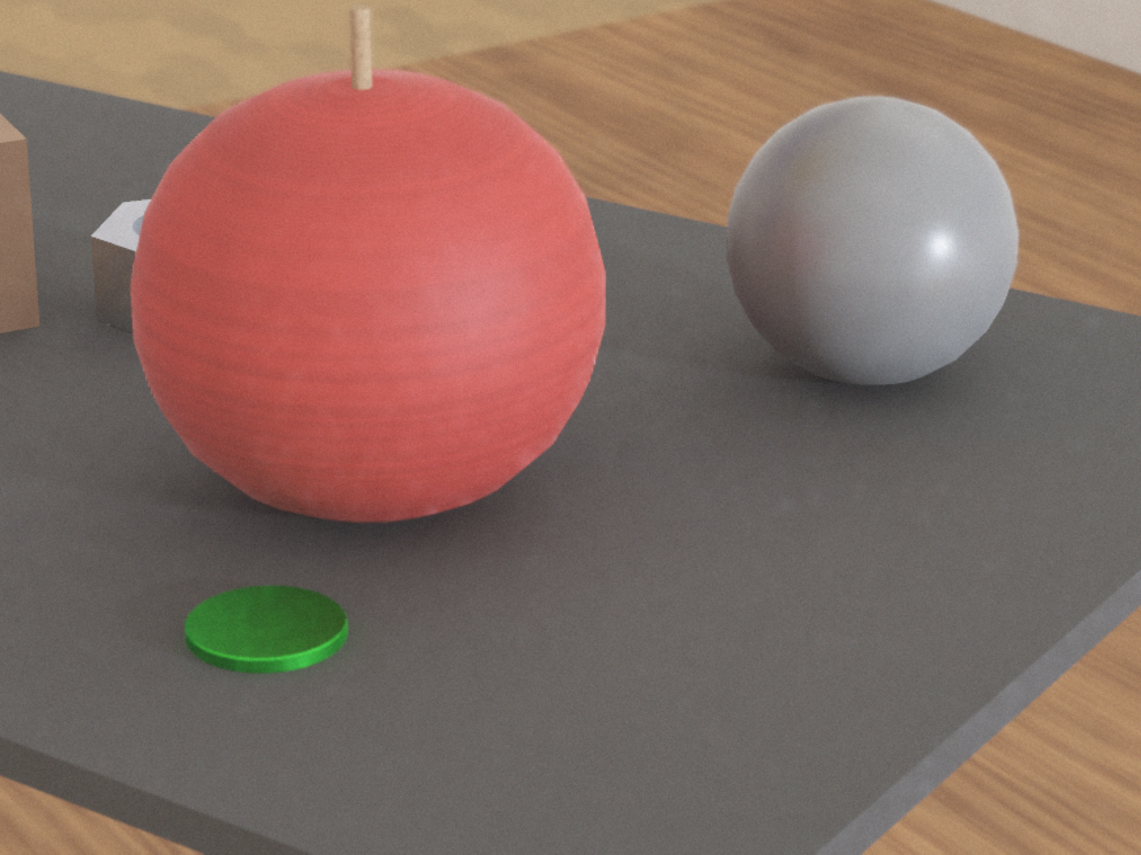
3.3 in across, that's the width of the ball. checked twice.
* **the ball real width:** 3.3 in
